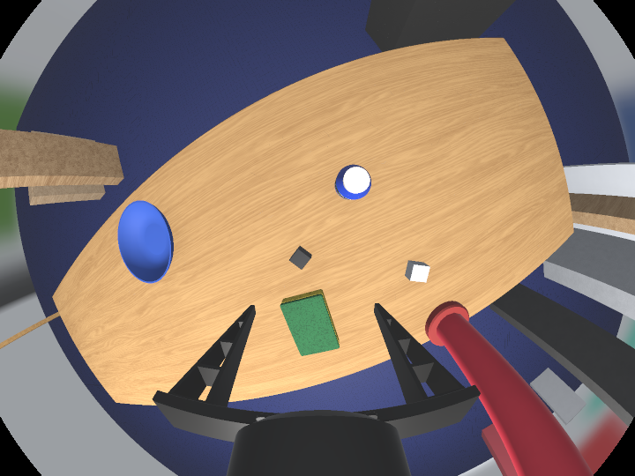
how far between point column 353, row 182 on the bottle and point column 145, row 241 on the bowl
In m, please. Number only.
0.405
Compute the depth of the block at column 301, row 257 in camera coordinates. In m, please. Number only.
0.332
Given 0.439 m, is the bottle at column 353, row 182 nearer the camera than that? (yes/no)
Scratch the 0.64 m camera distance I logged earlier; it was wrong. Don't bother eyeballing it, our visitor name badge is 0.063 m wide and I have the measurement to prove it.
Yes
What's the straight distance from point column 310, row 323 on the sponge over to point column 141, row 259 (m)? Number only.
0.354
